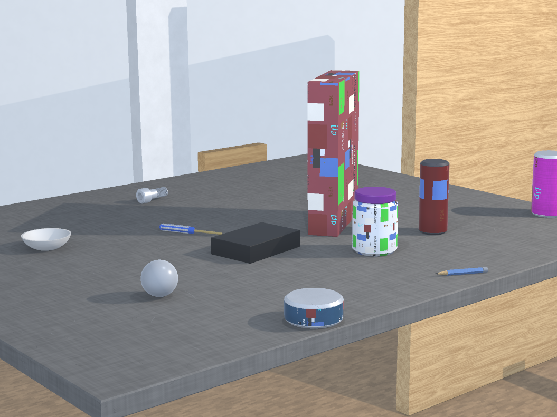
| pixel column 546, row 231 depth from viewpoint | 6.6 ft. |
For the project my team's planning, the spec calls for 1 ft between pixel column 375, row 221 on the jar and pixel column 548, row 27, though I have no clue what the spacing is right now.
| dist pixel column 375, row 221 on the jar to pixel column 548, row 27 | 6 ft. |
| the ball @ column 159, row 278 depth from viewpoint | 5.3 ft. |
